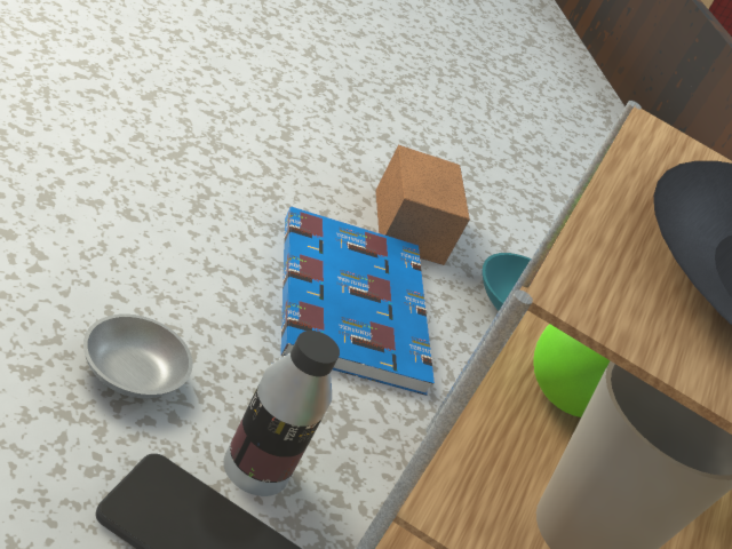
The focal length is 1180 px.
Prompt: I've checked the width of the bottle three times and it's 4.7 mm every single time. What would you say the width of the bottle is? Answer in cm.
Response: Roughly 4.7 centimetres. The 4.7 mm figure must have the wrong number or unit.

